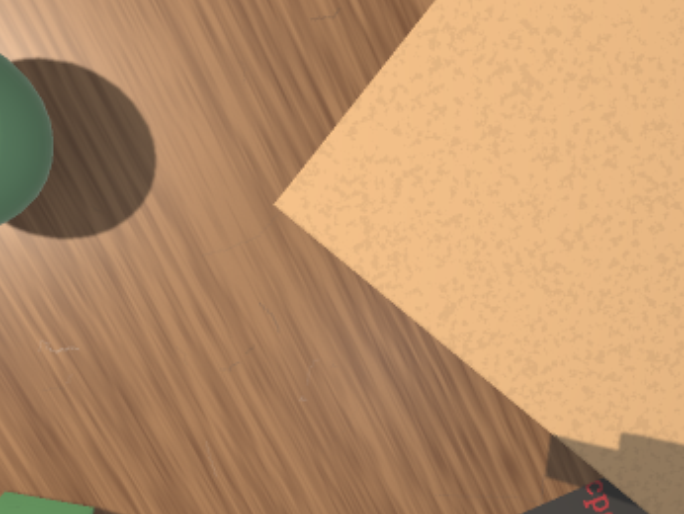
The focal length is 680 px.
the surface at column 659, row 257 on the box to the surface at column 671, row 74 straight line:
0.055 metres.
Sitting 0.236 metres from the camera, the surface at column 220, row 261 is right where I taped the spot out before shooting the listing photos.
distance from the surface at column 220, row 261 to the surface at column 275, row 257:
0.019 metres.
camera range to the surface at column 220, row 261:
0.236 metres.
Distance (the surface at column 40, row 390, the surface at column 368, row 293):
0.123 metres.
